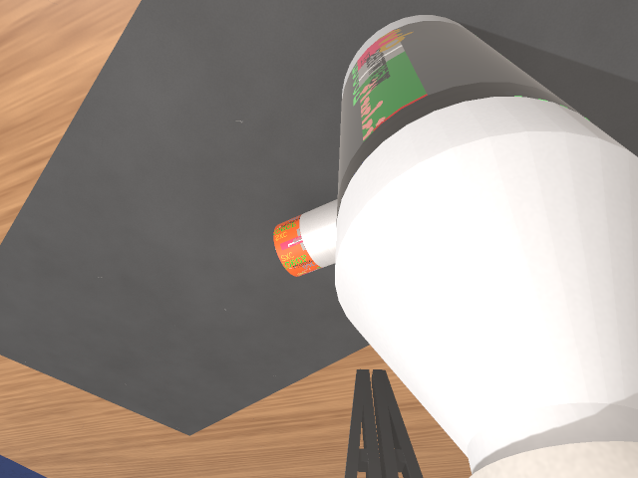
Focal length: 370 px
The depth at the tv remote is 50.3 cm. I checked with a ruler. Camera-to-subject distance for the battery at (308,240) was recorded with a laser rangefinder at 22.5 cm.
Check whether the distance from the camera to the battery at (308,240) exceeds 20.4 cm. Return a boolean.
true
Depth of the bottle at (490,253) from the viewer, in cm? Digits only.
6.4
